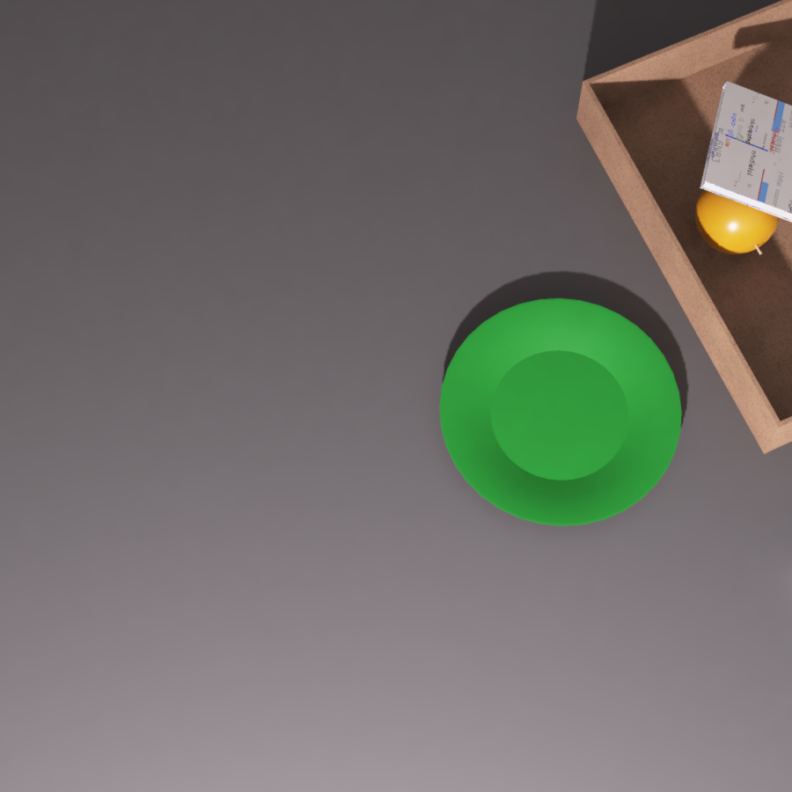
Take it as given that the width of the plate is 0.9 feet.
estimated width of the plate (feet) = 0.9
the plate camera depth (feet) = 7.1
